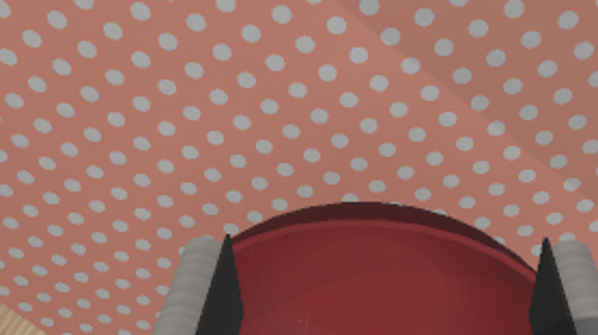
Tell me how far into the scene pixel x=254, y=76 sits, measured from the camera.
around 23.8 centimeters
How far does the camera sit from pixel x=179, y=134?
around 25.8 centimeters
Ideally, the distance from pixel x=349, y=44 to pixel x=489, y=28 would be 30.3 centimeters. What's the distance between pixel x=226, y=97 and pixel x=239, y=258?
around 7 centimeters
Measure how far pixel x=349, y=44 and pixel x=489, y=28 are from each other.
around 4.9 centimeters
